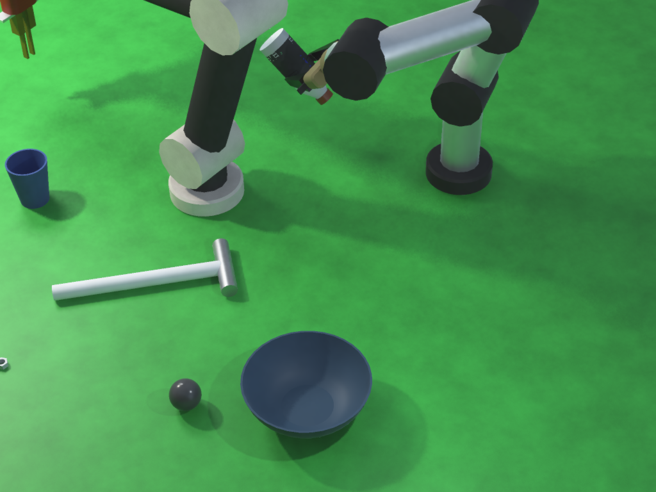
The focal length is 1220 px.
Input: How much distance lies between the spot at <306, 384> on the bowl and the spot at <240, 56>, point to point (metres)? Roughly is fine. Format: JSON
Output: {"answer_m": 0.5}
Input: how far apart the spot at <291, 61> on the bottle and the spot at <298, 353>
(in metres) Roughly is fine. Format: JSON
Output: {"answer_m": 0.6}
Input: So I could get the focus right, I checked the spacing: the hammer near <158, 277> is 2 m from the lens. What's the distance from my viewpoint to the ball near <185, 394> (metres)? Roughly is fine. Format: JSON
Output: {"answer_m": 1.8}
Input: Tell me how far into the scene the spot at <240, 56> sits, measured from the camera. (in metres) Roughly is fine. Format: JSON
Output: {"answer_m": 1.9}
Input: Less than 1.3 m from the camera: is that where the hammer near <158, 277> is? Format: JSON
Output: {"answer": false}
